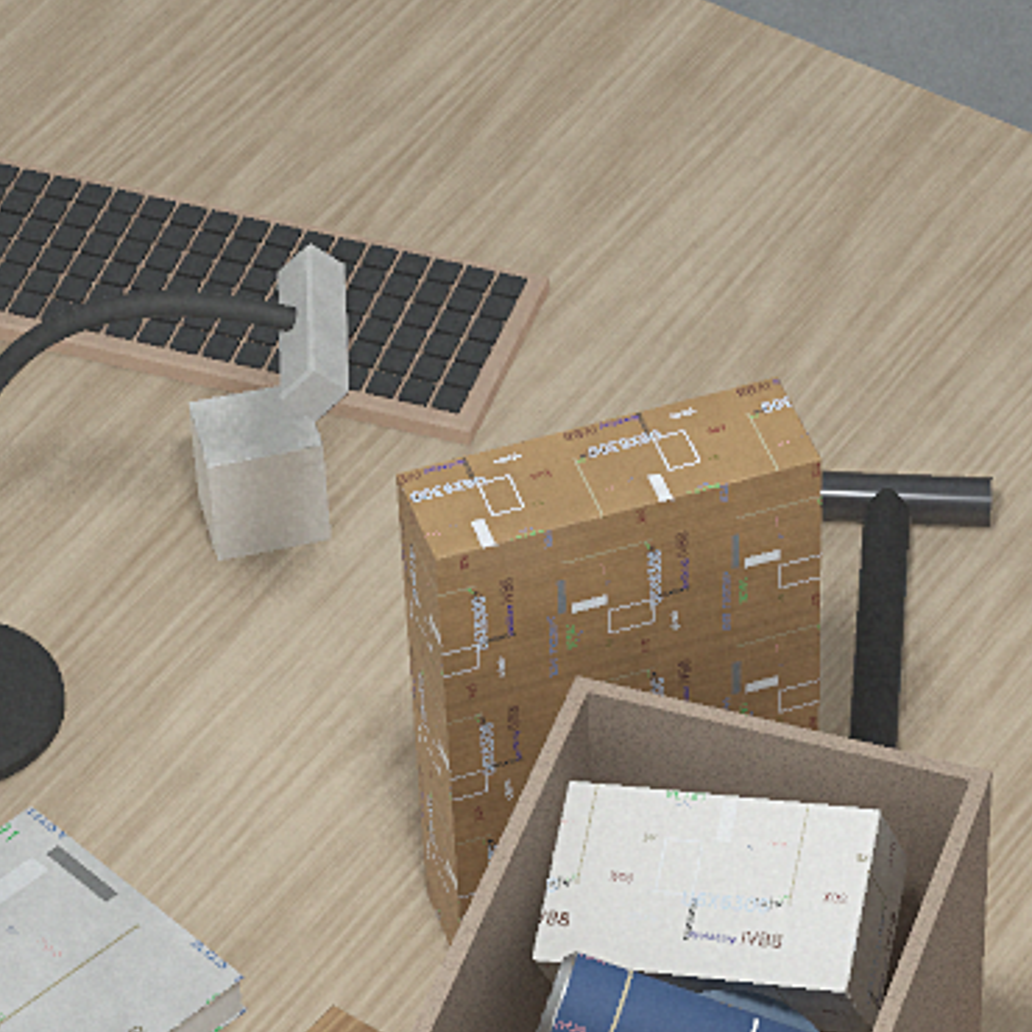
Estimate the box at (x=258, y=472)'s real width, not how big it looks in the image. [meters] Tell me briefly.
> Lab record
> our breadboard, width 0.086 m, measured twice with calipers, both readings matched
0.07 m, roughly.

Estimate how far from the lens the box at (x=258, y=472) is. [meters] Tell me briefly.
Approximately 2.77 m.

